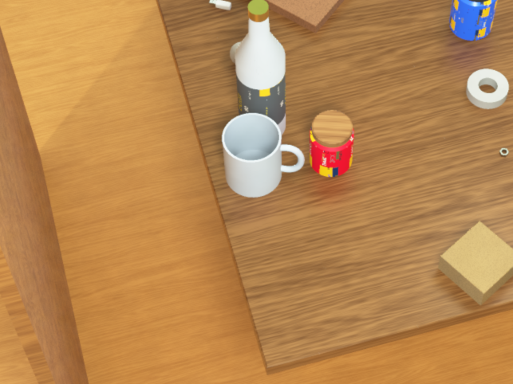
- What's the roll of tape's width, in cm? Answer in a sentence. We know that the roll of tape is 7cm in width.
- Width-wise, the roll of tape comes in at 7cm.
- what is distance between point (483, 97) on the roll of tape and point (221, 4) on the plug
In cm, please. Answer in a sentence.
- The straight-line distance between point (483, 97) on the roll of tape and point (221, 4) on the plug is 51cm.
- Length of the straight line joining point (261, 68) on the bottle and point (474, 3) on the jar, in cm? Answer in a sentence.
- Measured in 3D, the distance from point (261, 68) on the bottle to point (474, 3) on the jar is 44cm.
